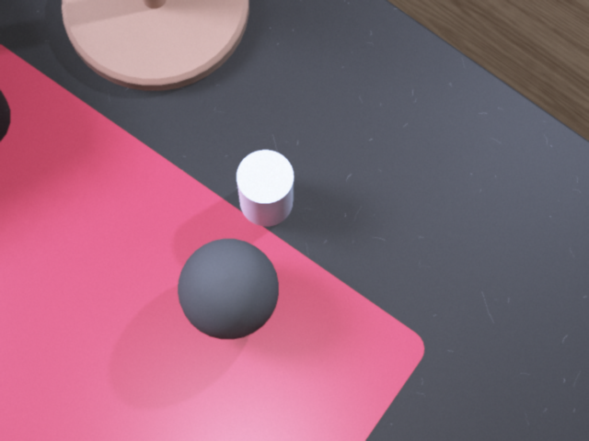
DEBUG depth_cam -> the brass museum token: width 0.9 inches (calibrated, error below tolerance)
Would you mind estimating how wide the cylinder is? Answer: The span of the cylinder from edge to edge is 1.2 inches.
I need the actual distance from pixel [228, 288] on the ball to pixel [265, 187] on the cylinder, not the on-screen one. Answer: Measured point to point, pixel [228, 288] on the ball and pixel [265, 187] on the cylinder are 2.6 inches apart.
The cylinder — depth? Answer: The range from the camera to the cylinder is 22 inches.
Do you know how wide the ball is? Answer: The true width of the ball is 2.2 inches.
